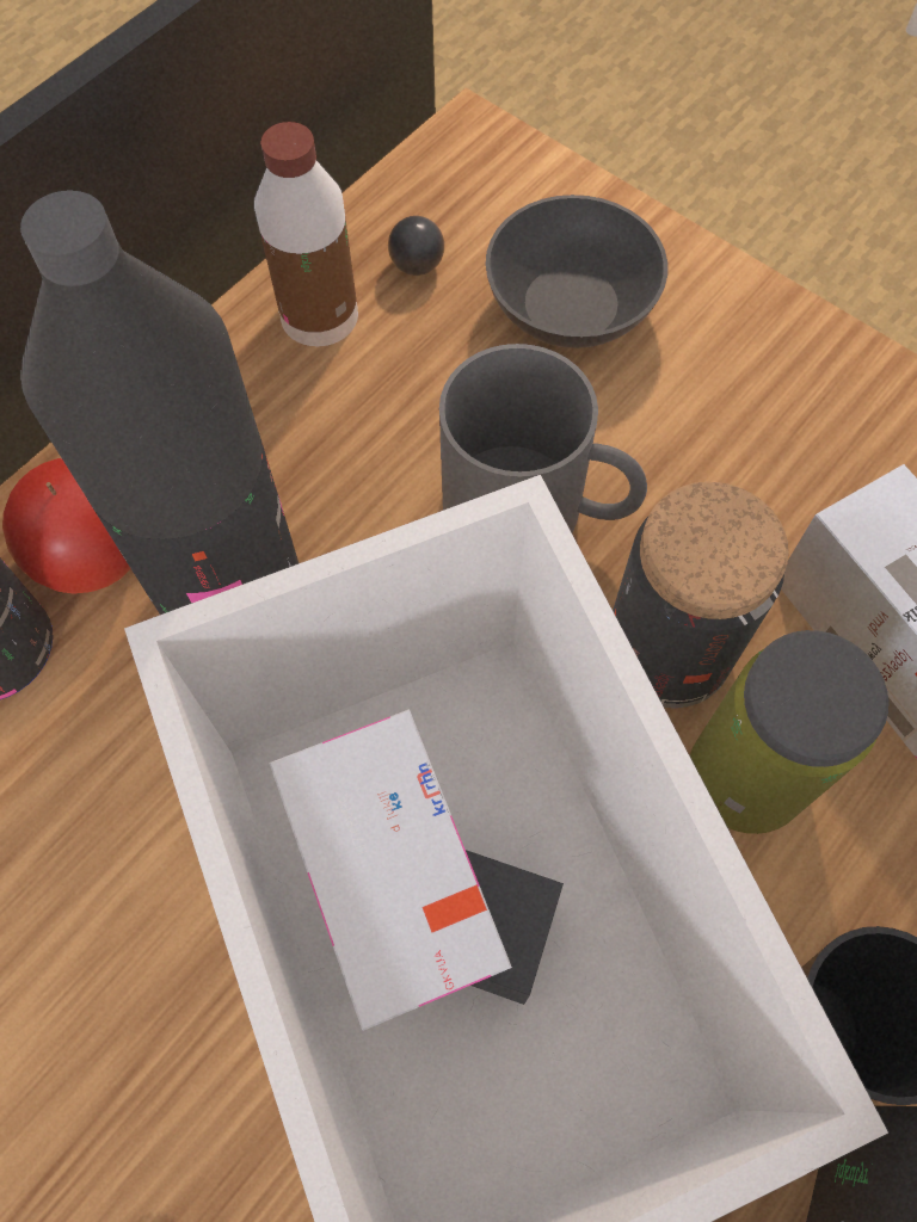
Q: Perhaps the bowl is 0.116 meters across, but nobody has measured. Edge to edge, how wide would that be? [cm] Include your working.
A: Distance: about 72.3 cm
Edges: (486, 271), (666, 271)
Size in the image = 666 - 486 = 180 px
Focal length: about 1080 px
Physical size = distance * size in the image / focal length = 72.3 * 180 / 1080 = 12.1 cm
